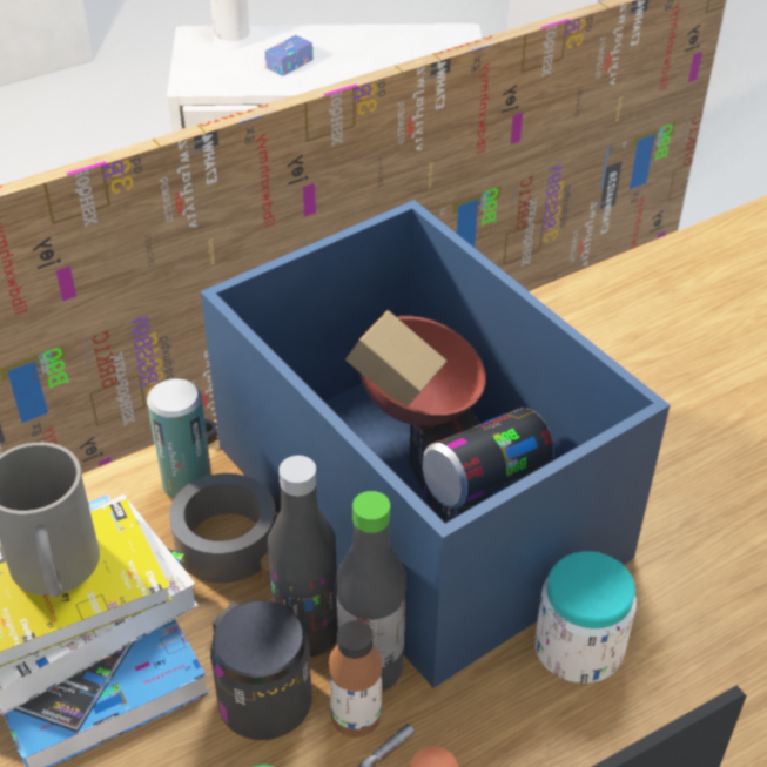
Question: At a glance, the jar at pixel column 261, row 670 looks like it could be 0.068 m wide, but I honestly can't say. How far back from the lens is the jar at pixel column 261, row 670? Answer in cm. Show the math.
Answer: Physical size ≈ 8.3 cm
Edge pixels: (212, 673), (310, 667)
Size in pixels = √((310 − 212)² + (673 − 667)²) = 98 px
Focal length ≈ 1280 px
Distance from the camera = focal length × physical size / size in pixels = 1280 × 8.3 / 98 = 108.4 cm
